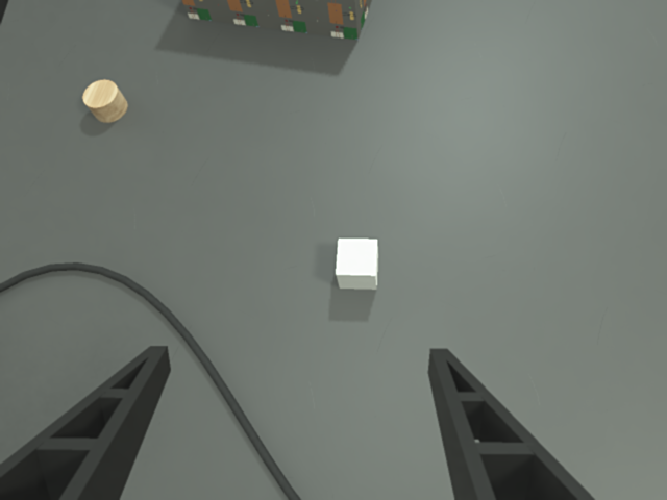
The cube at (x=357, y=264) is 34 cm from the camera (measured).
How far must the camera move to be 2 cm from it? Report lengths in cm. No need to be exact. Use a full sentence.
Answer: Going by the figure you gave, it's 32 cm.
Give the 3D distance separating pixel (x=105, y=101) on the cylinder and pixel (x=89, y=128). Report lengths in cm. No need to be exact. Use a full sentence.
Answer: Going straight from pixel (x=105, y=101) on the cylinder to pixel (x=89, y=128) covers 3 cm.
